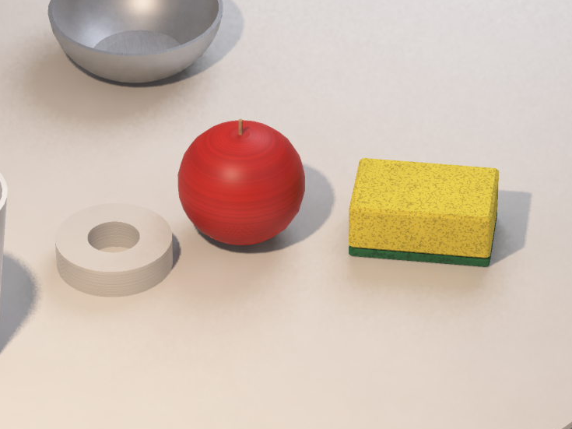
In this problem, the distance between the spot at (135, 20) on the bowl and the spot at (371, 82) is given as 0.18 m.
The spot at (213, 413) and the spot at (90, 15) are 0.44 m apart.
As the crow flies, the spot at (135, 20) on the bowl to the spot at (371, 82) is 0.18 m.
